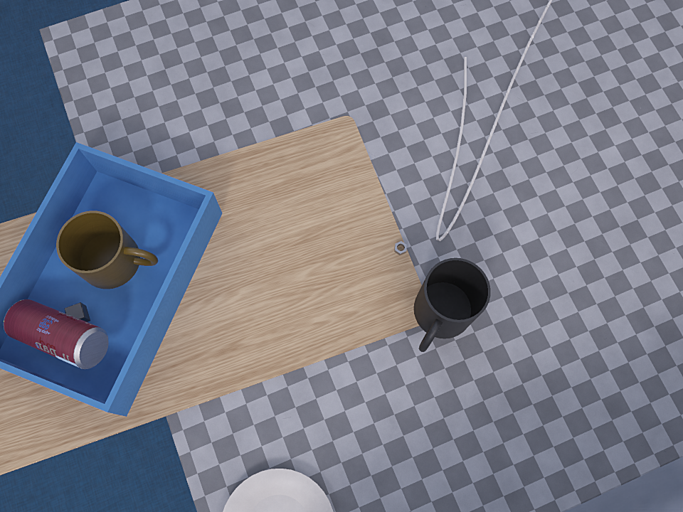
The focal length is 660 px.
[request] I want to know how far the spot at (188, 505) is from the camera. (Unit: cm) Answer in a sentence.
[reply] The depth of the spot at (188, 505) is 148 centimeters.
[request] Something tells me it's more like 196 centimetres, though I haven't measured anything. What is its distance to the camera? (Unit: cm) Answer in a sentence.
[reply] Relative to the camera, the spot at (188, 505) sits at a depth of 148 centimeters.
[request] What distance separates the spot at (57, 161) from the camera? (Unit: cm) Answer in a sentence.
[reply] Along the camera's viewing axis, the spot at (57, 161) is 173 centimeters out.
